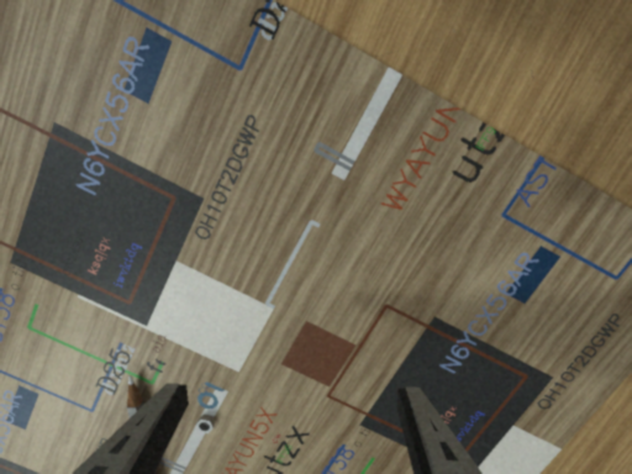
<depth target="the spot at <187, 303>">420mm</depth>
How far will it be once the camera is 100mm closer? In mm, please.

320mm

